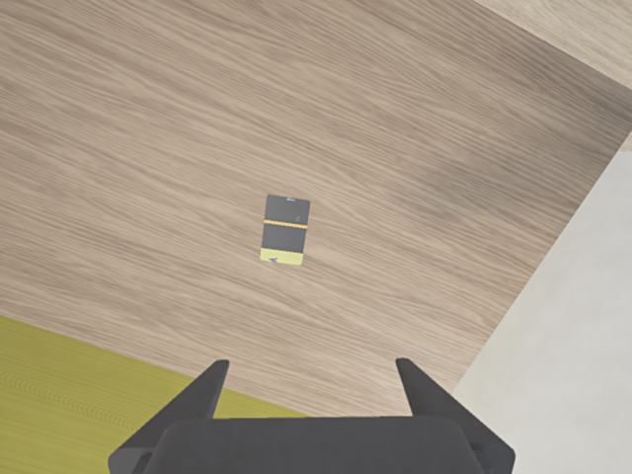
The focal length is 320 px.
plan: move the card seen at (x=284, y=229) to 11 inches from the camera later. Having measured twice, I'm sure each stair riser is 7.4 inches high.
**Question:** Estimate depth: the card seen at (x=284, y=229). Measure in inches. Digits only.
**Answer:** 15.7

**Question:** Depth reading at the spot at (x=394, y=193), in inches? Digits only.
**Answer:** 15.3

